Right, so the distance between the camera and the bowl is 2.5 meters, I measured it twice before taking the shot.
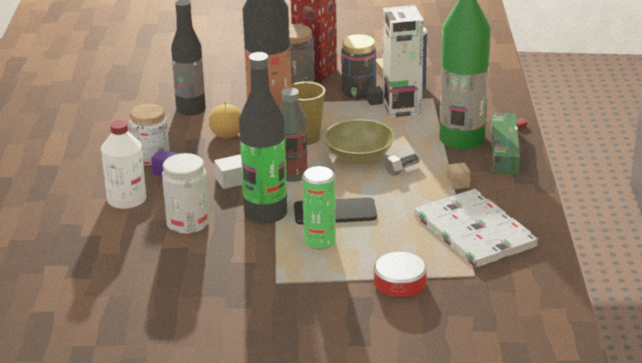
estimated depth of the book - 2.22 meters
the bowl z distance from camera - 2.5 meters
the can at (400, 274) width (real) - 0.08 meters
